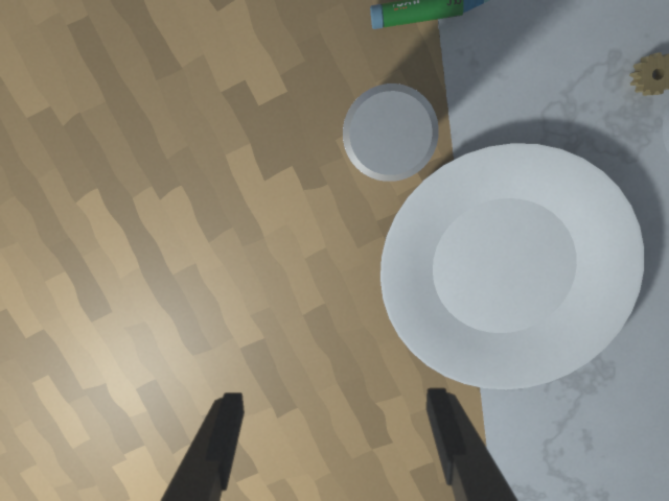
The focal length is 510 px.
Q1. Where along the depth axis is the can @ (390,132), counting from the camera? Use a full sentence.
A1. The distance between the lens and the can @ (390,132) is 276 millimeters.

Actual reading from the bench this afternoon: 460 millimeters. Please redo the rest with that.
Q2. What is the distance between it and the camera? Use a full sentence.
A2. In camera coordinates, the can @ (390,132) has a depth of 460 millimeters.

